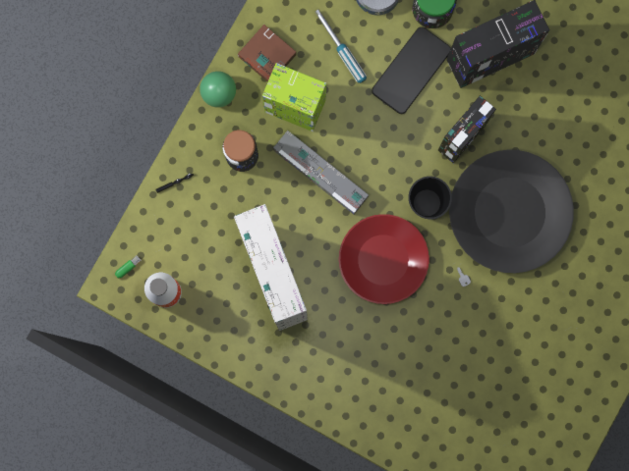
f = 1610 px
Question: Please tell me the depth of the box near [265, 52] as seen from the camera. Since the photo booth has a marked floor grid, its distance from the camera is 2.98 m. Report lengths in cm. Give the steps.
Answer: Depth = 298.0 cm, as given
There's nothing to calculate: the depth is 298.0 cm.
